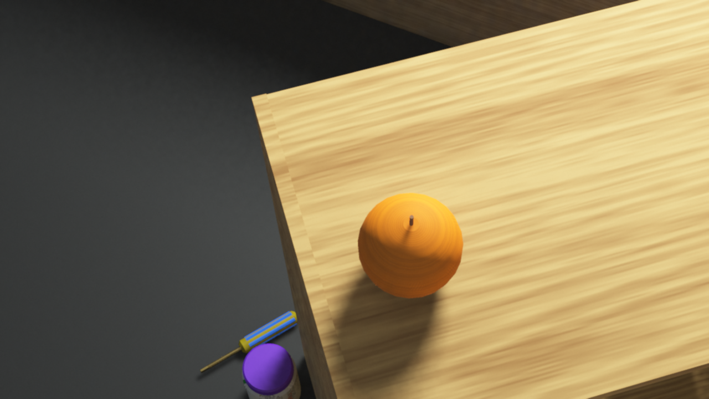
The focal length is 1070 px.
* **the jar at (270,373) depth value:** 119cm
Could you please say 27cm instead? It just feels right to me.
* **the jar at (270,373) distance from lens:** 119cm
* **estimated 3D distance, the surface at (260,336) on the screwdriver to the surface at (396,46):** 47cm
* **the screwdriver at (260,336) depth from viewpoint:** 129cm
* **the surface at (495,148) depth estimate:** 76cm
